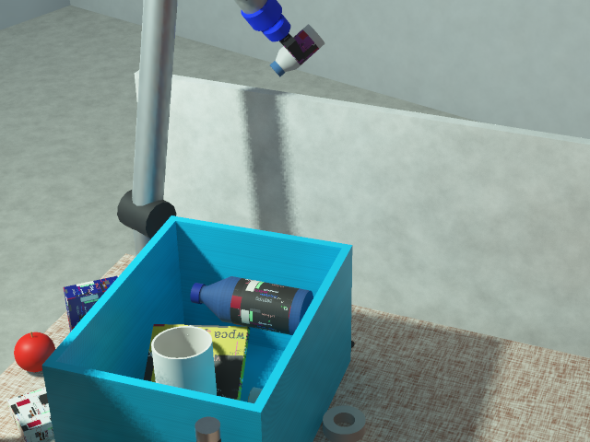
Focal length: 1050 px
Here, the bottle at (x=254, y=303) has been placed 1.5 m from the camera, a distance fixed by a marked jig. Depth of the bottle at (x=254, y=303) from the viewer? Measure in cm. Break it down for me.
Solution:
Distance: about 150.0 cm (from the question)
No estimate is needed, so the answer is 150.0 cm.
